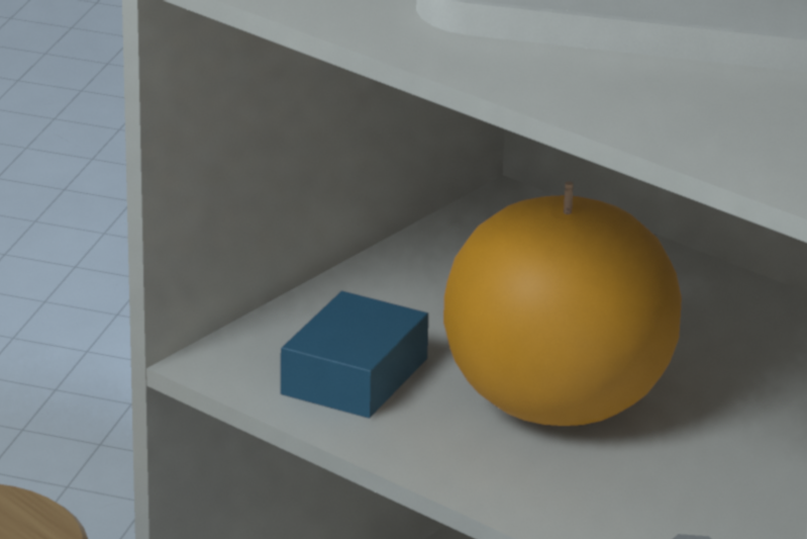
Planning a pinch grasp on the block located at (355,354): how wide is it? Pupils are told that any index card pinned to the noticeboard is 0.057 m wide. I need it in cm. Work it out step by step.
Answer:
Depth ≈ 103.1 cm
Edge pixels: (291, 338), (416, 370)
Span in the image = √((416 - 291)² + (370 - 338)²) = 129 px
Focal length ≈ 3190 px
True span = depth × span in the image / focal length = 103.1 × 129 / 3190 = 4.2 cm
